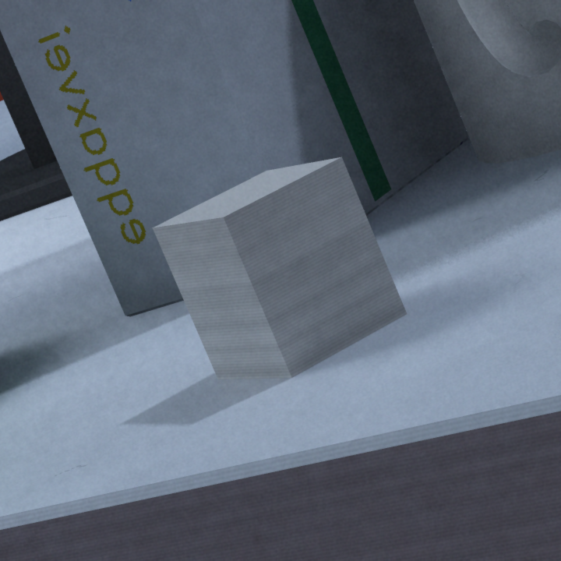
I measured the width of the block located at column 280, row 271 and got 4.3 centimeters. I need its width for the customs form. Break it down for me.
Real size = 4.3 cm (your figure)
Answer: 4.3 cm
